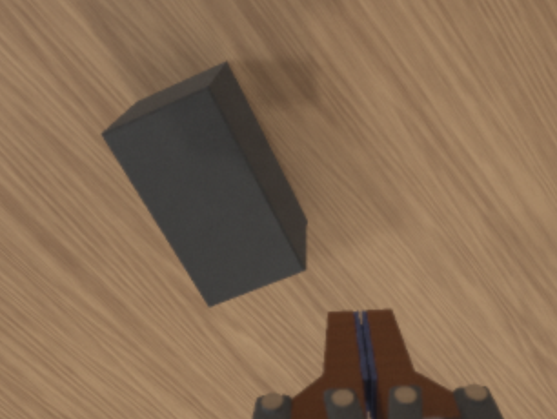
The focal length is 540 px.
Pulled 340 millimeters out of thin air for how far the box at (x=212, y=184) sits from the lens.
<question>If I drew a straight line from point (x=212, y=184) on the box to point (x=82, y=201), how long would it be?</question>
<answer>70 millimeters</answer>
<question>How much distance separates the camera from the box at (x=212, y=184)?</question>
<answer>162 millimeters</answer>
